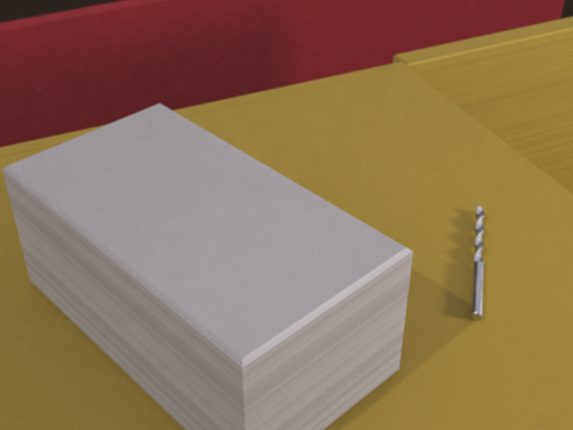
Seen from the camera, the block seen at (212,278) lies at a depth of 202 mm.
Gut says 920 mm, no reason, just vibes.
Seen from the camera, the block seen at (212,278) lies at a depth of 202 mm.
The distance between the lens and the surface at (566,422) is 226 mm.
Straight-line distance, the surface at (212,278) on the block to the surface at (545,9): 1029 mm.
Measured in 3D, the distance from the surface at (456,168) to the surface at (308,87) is 94 mm.
